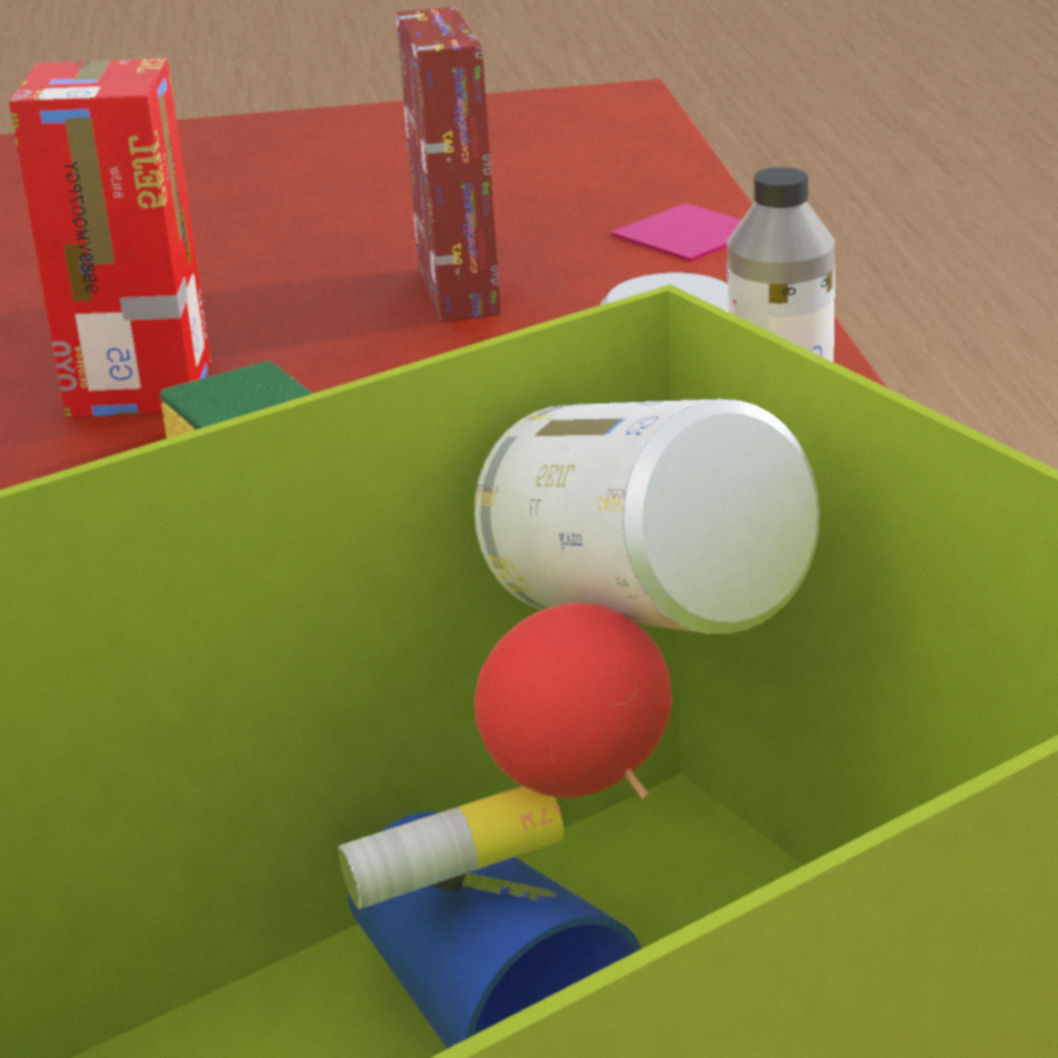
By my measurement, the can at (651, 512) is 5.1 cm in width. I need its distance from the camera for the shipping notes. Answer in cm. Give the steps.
True size ≈ 5.1 cm (your figure)
Opposite edges: (647, 403), (647, 624)
Apparent size = 624 − 403 = 221 px
Focal length ≈ 2100 px
Distance = focal length × true size / apparent size = 2100 × 5.1 / 221 = 48.5 cm
